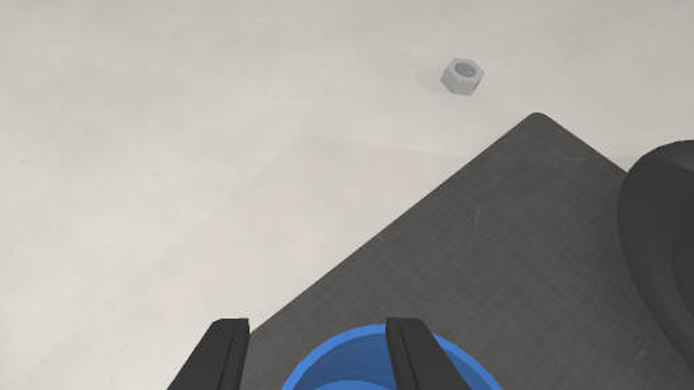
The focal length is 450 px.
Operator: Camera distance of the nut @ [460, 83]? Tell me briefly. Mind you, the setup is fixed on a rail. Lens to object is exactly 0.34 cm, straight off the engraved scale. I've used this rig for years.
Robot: That 0.34 cm doesn't fit this picture. I'd estimate 0.34 m.
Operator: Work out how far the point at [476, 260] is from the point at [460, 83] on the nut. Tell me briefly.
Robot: roughly 0.14 m
